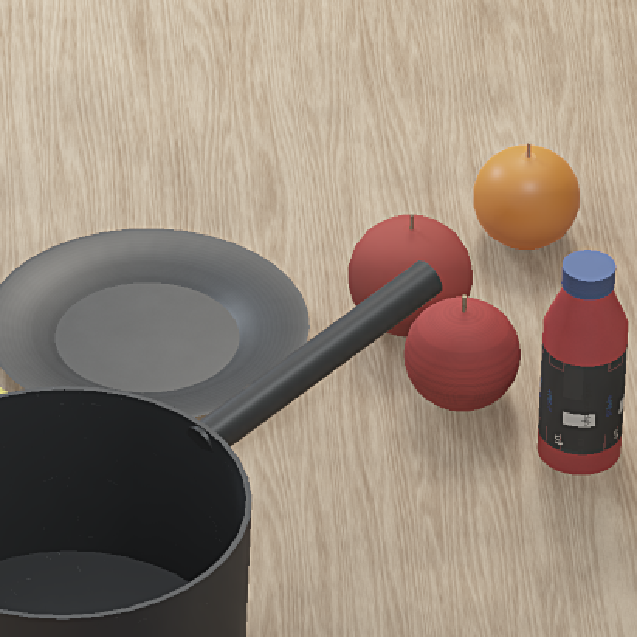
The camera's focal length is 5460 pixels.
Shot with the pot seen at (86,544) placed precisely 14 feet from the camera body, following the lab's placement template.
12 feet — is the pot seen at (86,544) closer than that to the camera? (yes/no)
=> no
